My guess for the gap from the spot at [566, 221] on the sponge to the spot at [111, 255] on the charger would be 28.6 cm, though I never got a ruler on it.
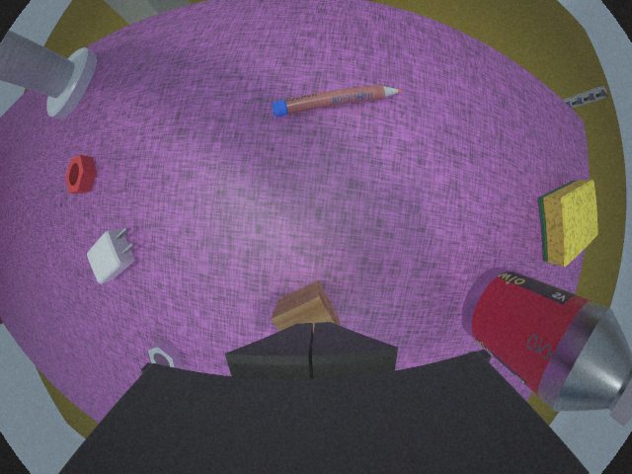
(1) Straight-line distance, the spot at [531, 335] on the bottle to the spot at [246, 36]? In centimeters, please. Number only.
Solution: 27.3
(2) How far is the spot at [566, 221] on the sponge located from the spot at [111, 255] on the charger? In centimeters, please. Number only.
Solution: 36.3
